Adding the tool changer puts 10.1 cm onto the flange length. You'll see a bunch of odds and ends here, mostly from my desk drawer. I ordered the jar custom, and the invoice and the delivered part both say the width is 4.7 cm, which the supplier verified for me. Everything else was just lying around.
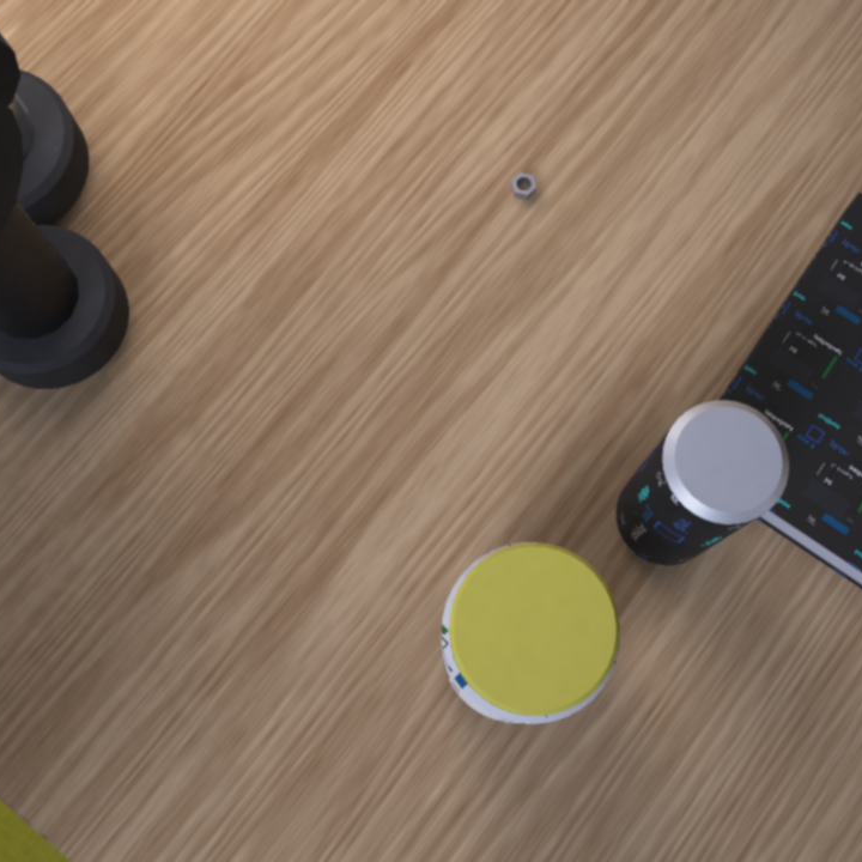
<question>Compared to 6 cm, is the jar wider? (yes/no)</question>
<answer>no</answer>
